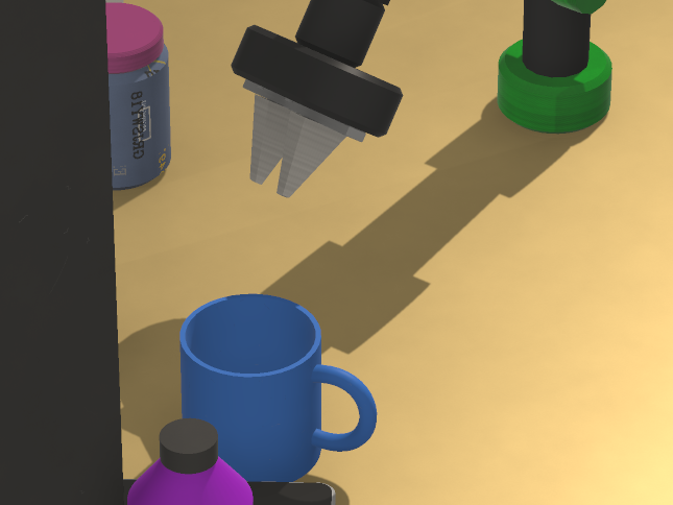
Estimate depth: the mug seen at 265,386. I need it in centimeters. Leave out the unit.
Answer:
215
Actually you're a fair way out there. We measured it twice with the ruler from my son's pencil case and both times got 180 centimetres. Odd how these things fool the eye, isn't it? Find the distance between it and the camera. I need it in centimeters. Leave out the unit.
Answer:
180
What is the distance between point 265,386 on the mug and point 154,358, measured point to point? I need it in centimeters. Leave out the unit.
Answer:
13
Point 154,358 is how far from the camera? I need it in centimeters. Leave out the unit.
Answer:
192
